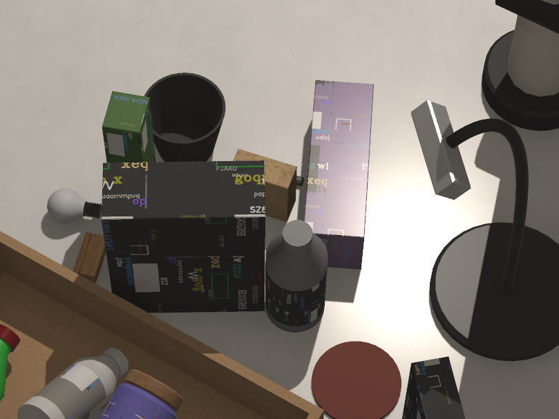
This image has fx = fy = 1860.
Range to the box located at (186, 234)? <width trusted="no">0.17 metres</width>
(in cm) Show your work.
Actual size ≈ 15.8 cm
Edge pixels: (104, 238), (265, 235)
Apparent size = √((265 − 104)² + (238 − 235)²) = 161 px
Distance from the camera = focal length × actual size / apparent size = 1860 × 15.8 / 161 = 182.5 cm
